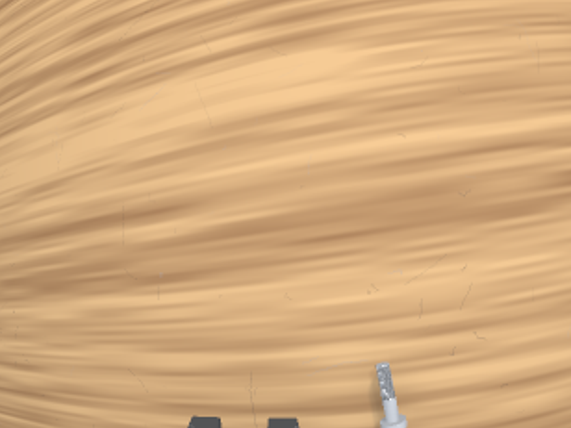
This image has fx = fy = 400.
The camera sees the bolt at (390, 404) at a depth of 10 cm.
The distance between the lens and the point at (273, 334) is 11 cm.
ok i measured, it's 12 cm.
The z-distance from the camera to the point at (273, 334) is 12 cm.
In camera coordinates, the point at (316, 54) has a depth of 12 cm.
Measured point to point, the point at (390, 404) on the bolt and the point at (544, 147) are 9 cm apart.
